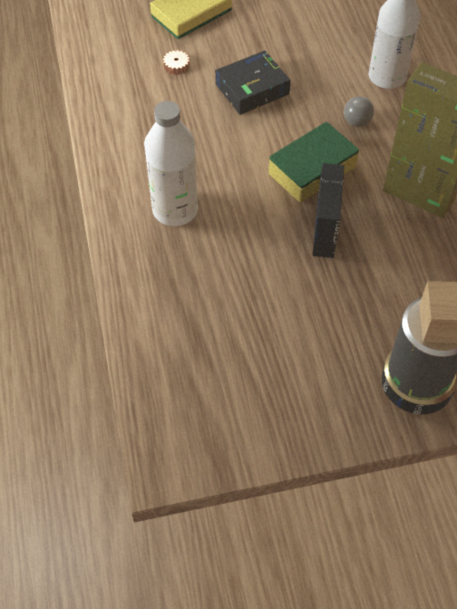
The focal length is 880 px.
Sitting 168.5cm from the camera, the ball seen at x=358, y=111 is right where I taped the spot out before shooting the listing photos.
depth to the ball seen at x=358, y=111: 168.5cm
